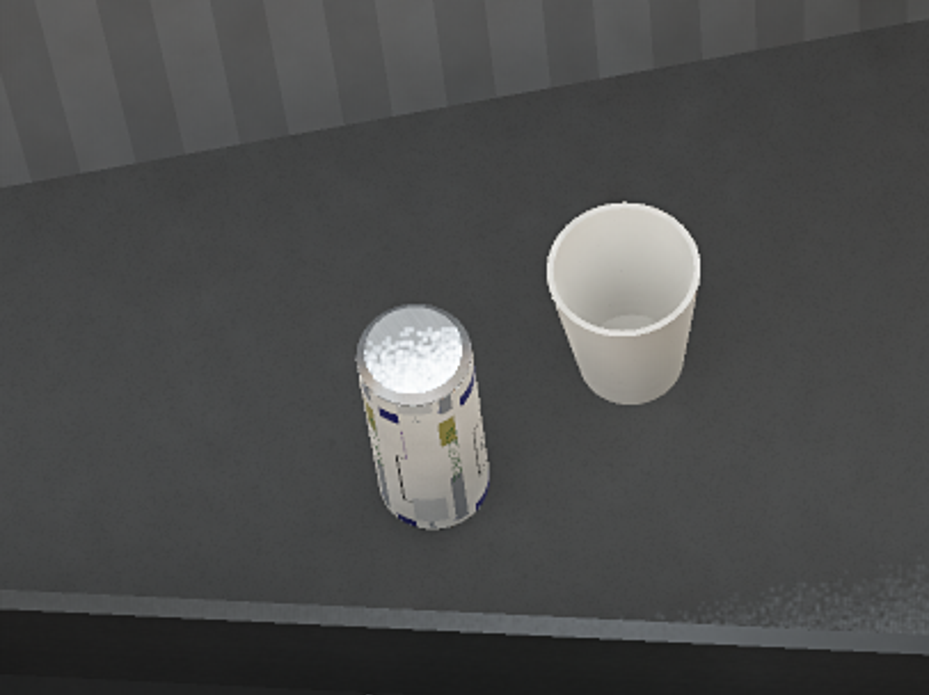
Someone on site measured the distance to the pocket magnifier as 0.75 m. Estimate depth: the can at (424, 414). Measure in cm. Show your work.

True size ≈ 5.2 cm
Opposite edges: (369, 425), (480, 407)
Apparent size = sqrt((480 - 369)^2 + (425 - 407)^2) = 112 px
Focal length ≈ 5060 px
Depth = focal length * true size / apparent size = 5060 * 5.2 / 112 = 234.9 cm
